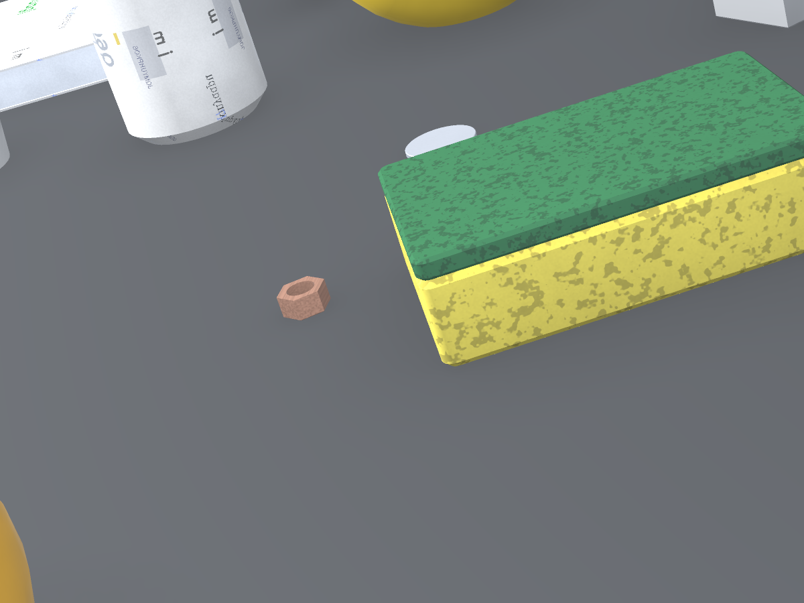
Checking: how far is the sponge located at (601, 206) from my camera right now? roughly 36.7 centimeters
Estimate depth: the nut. roughly 42.9 centimeters
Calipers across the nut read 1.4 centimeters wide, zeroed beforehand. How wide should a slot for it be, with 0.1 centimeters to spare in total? 1.5 centimeters
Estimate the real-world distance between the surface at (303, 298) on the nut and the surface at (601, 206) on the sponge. roughly 9.7 centimeters
